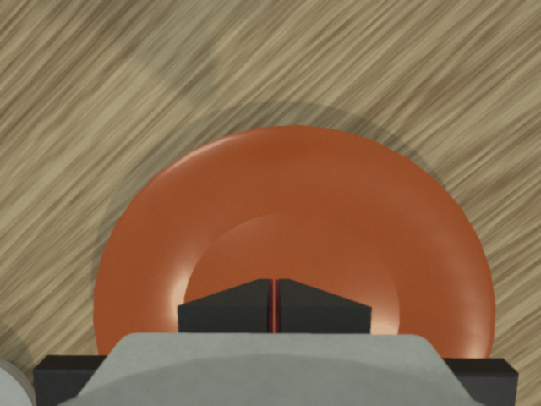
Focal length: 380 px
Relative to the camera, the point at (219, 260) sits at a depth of 0.213 m.
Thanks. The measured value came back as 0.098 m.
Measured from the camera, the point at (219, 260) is 0.098 m away.
